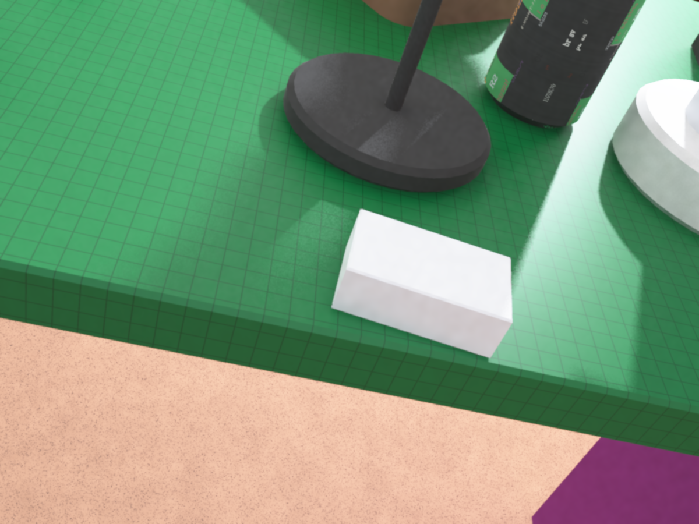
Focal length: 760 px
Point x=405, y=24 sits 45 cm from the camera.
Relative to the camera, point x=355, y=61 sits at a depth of 37 cm.
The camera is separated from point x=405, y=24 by 45 cm.
